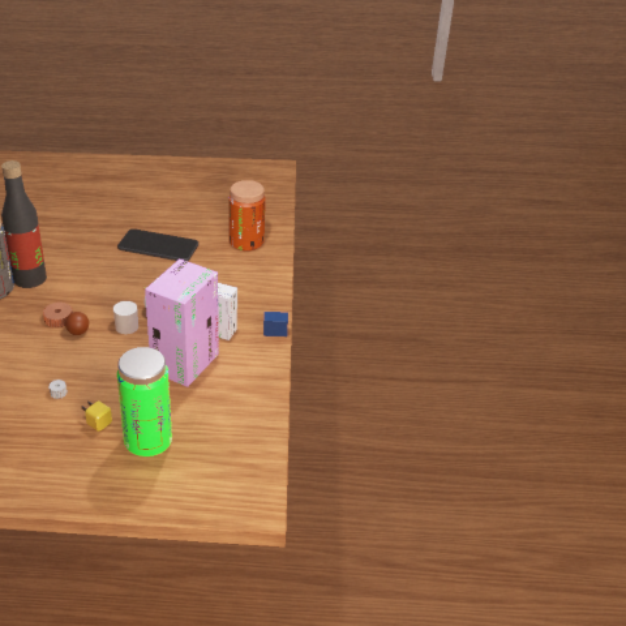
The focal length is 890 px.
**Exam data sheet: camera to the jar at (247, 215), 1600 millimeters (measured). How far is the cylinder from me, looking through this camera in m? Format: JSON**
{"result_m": 1.44}

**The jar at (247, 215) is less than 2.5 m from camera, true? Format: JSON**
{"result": true}

